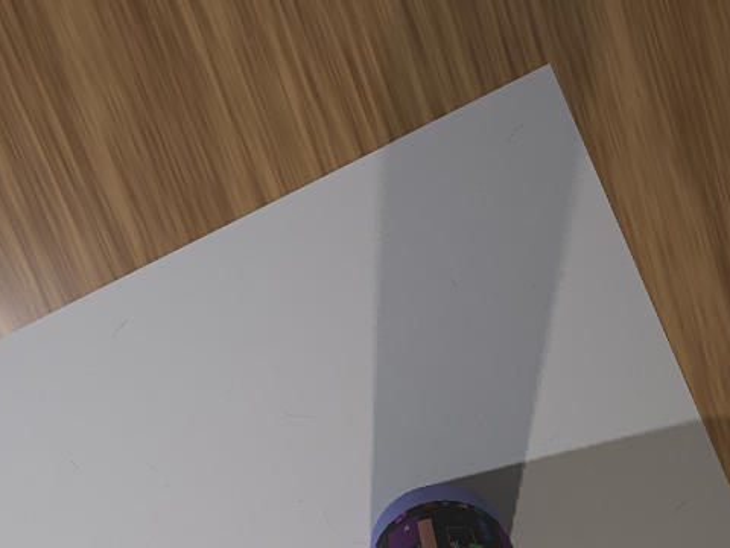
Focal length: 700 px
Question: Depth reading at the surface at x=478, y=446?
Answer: 32.2 cm

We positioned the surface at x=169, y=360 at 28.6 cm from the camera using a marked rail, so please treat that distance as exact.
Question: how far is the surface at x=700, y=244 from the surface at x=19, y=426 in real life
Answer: 29 cm

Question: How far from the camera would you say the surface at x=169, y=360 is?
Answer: 28.6 cm

